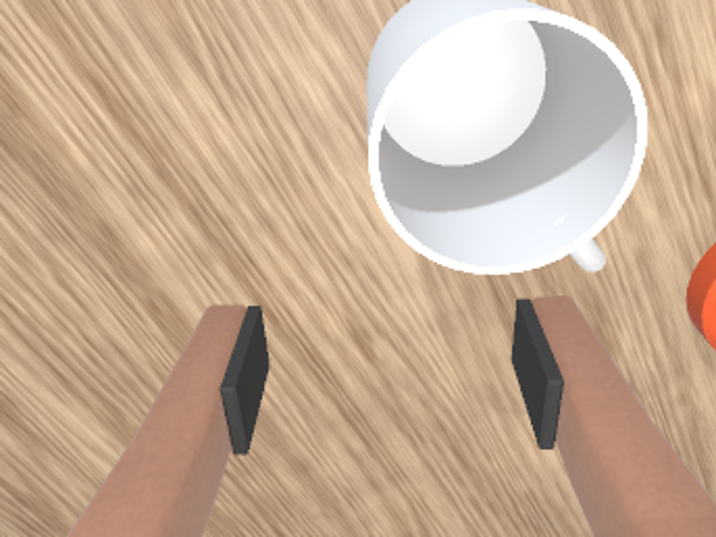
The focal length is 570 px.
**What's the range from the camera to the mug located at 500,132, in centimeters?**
27cm

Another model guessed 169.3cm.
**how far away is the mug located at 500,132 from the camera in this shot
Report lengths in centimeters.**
27cm

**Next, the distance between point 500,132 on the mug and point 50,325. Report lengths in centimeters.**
27cm

